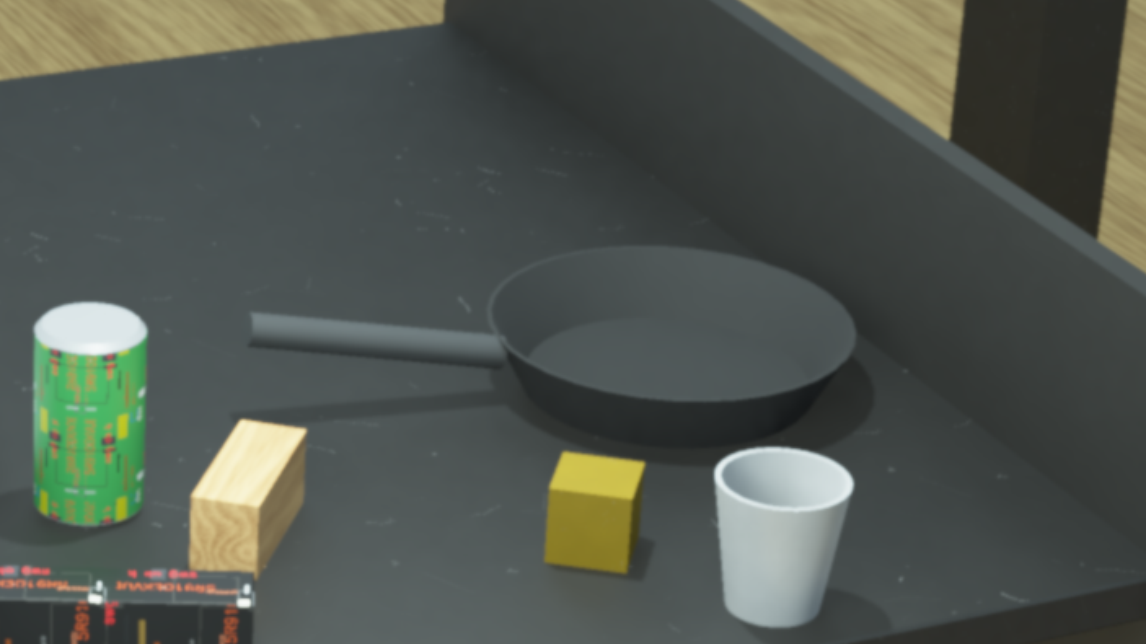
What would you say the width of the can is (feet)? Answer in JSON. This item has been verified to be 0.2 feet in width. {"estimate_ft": 0.2}
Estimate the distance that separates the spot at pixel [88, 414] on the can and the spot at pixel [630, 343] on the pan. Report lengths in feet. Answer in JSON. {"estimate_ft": 1.4}
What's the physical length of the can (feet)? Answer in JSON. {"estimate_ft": 0.4}
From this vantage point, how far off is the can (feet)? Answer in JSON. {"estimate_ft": 7.7}
